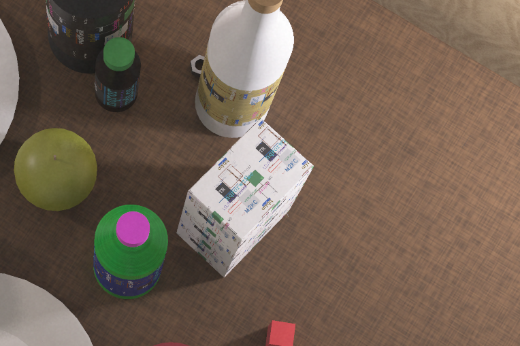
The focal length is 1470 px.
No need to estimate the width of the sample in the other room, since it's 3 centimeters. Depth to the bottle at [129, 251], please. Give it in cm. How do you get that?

Physical size ≈ 6.5 cm
Endpoints: (94, 246), (164, 257)
Apparent size = √((164 - 94)² + (257 - 246)²) = 71 px
Distance from the camera = focal length × physical size / apparent size = 1470 × 6.5 / 71 = 134.6 cm
